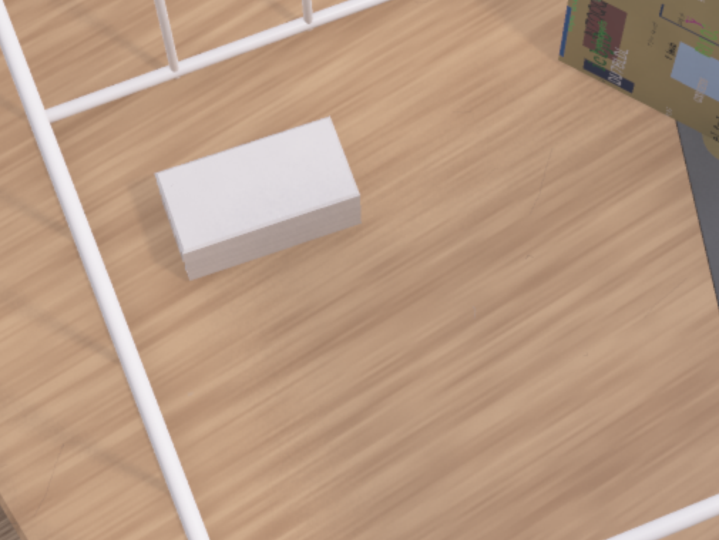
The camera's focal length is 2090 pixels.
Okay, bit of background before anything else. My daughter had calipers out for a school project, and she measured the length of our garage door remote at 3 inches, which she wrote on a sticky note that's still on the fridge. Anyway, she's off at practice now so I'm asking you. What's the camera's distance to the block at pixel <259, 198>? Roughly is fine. approximately 28 inches
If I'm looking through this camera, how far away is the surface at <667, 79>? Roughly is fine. approximately 29 inches
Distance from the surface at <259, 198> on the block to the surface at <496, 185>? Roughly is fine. approximately 4 inches
